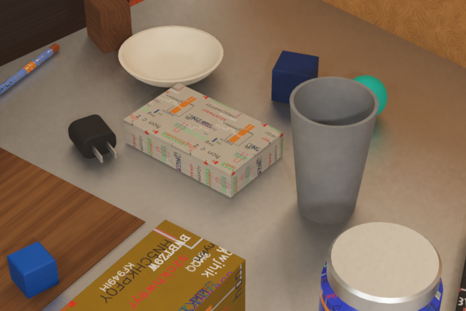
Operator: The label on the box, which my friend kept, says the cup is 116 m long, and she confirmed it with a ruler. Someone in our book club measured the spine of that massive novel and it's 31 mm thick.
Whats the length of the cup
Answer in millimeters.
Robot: Roughly 116 mm. The 116 m figure must have the wrong number or unit.
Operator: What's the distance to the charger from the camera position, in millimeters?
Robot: 834 mm.
